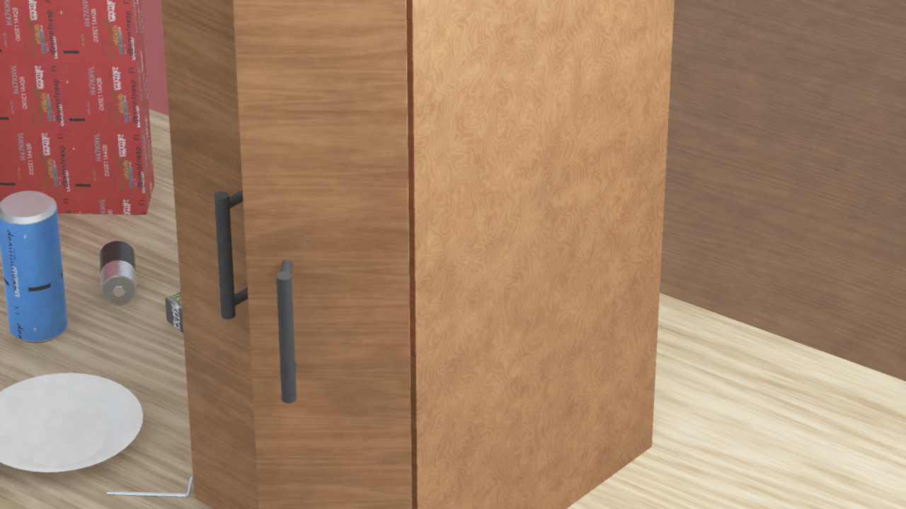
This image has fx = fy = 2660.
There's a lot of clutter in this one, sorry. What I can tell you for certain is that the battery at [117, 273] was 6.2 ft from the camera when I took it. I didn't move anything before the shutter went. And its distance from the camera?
6.2 ft.
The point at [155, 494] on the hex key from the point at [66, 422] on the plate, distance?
Roughly 0.3 ft.
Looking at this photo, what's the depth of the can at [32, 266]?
Roughly 6 ft.
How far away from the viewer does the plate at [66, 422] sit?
Roughly 5.8 ft.
